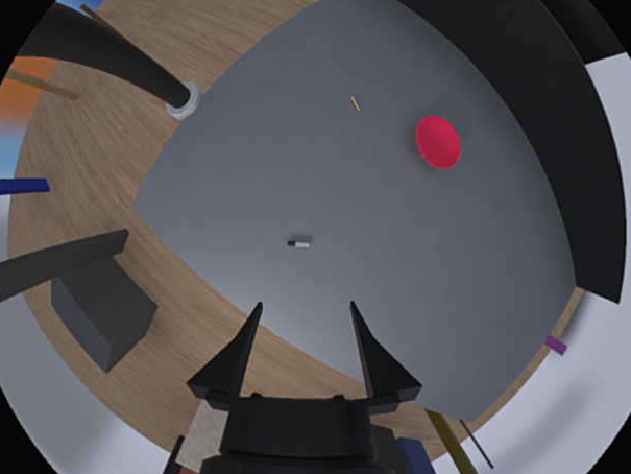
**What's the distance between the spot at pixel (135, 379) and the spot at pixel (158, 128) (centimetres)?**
254.4

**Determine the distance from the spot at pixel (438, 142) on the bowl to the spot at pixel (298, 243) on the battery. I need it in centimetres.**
39.6

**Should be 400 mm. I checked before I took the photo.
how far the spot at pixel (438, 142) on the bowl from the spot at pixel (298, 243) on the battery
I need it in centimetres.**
40

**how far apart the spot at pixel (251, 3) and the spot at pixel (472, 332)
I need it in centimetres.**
246.8

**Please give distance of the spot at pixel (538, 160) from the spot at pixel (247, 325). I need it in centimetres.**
93.1

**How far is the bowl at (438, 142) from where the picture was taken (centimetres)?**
43.1

